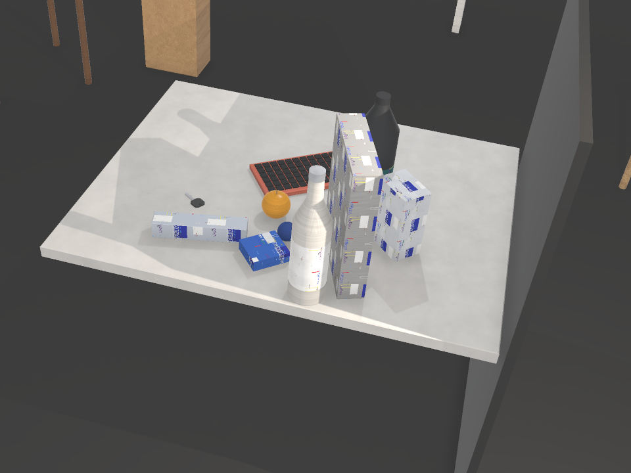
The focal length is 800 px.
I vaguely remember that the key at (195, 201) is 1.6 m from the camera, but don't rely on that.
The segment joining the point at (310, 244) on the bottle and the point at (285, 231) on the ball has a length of 0.23 m.
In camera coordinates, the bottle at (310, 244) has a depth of 1.48 m.
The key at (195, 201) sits 1.8 m from the camera.
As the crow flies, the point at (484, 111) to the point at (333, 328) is 1.48 m.
